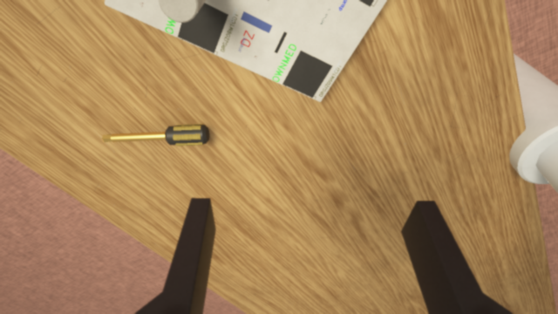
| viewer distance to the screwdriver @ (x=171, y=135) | 33.2 centimeters. |
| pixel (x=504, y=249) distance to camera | 48.4 centimeters. |
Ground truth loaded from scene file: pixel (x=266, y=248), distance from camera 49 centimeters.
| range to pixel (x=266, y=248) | 49 centimeters. |
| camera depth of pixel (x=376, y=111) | 33.2 centimeters. |
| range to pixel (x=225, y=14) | 26.2 centimeters. |
